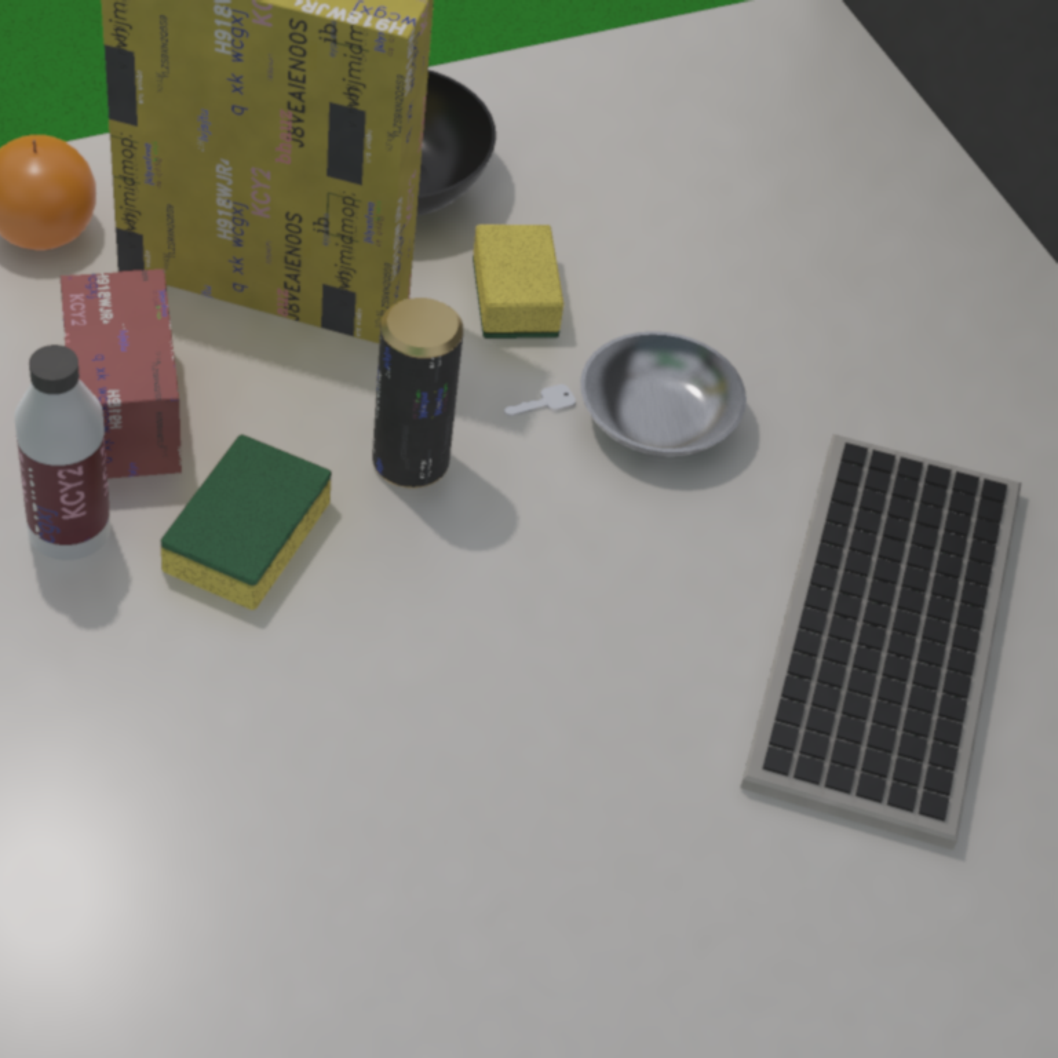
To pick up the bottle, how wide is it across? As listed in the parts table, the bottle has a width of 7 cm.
7 cm

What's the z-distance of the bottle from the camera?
180 cm

